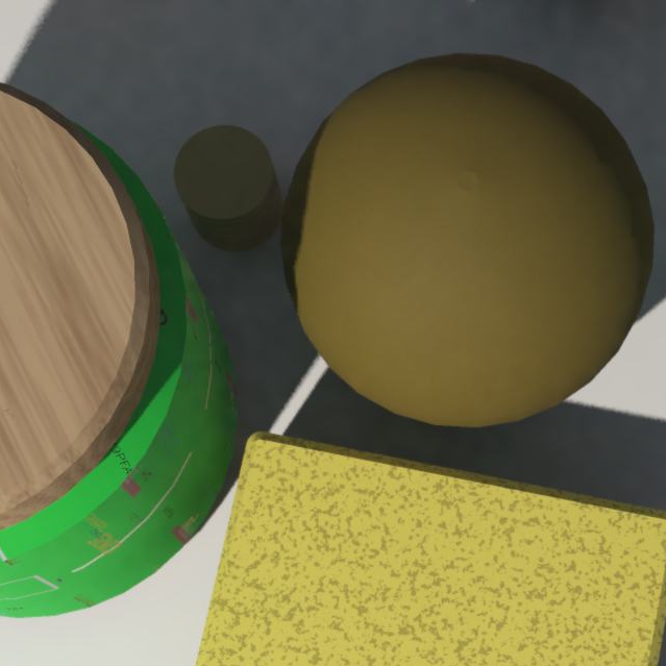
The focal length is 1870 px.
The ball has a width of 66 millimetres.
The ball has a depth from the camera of 312 millimetres.
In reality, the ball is 66 millimetres wide.
